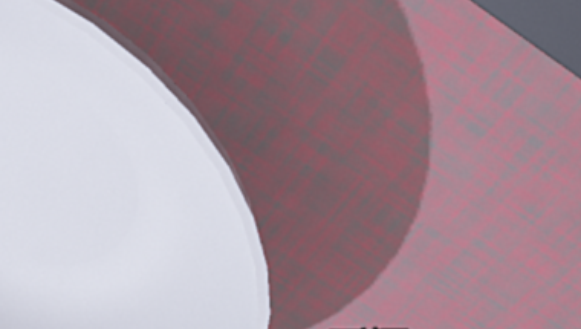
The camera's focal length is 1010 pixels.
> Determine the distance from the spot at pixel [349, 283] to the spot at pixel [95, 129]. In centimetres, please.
Around 8.5 centimetres, point to point.
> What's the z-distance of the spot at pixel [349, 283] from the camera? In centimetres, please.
About 30.1 centimetres.
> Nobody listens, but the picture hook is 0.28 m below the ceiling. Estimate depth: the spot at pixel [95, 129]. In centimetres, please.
Roughly 28.8 centimetres.
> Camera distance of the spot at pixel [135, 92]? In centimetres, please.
Looks like 27.3 centimetres.
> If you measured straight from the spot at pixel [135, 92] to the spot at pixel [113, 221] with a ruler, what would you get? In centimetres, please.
The distance is about 4.9 centimetres.
